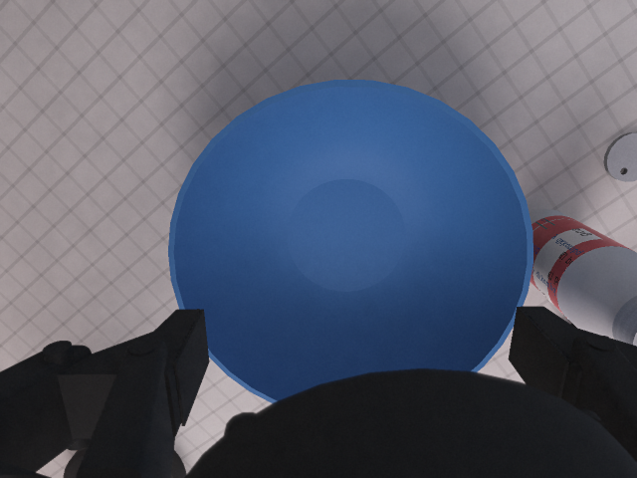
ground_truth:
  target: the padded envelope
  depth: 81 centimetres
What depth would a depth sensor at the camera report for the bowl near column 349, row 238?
~27.1 centimetres
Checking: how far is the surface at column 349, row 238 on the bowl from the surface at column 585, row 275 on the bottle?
~12.8 centimetres
